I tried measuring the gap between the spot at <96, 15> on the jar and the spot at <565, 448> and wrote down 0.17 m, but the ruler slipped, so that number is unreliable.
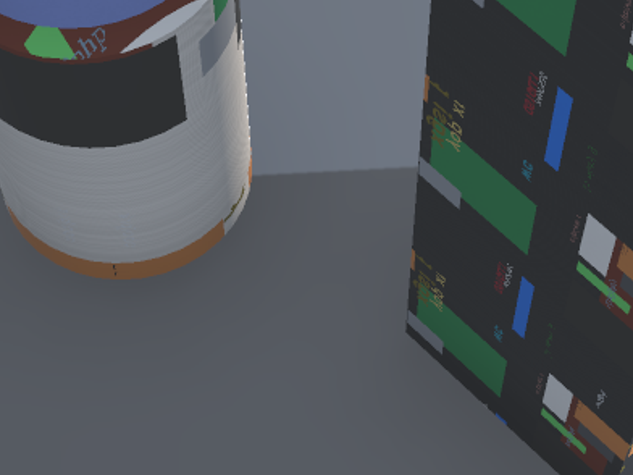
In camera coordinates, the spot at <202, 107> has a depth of 0.411 m.
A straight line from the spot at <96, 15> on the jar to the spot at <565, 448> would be 0.149 m long.
